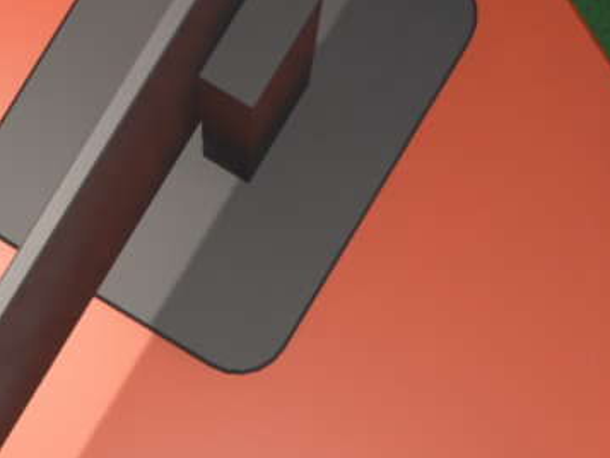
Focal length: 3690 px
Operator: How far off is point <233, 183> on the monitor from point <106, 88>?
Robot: 0.07 m
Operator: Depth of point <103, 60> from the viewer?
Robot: 1.73 m
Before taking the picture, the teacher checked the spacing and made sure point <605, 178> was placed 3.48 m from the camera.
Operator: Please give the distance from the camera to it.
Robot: 3.48 m
